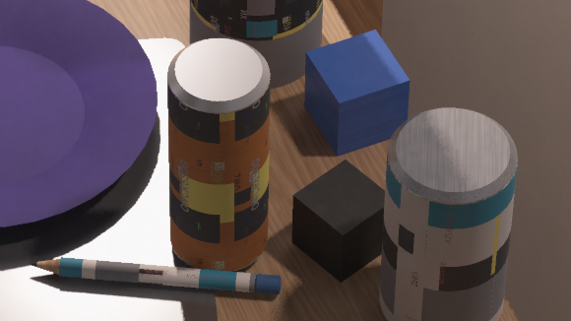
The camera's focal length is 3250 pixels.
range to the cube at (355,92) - 6 feet
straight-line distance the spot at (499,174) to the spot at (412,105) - 3 feet
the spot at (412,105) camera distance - 9 feet
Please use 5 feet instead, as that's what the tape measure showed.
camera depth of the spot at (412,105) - 5 feet
